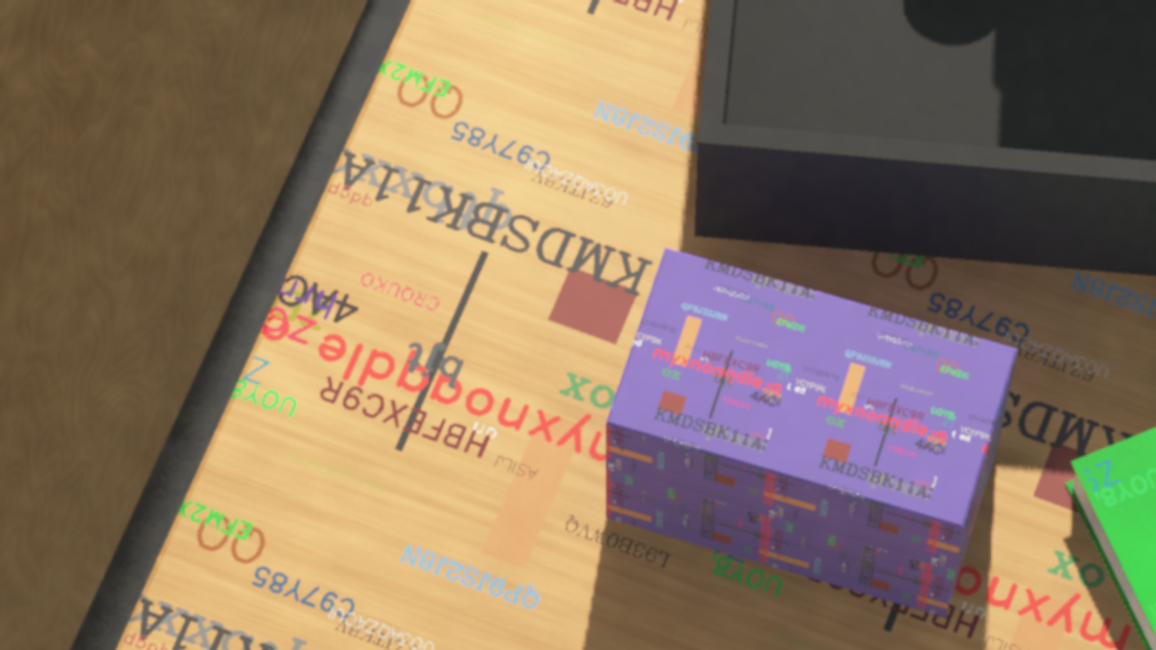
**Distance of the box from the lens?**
approximately 1.47 m

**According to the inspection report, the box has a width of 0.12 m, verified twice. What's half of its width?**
0.06 m

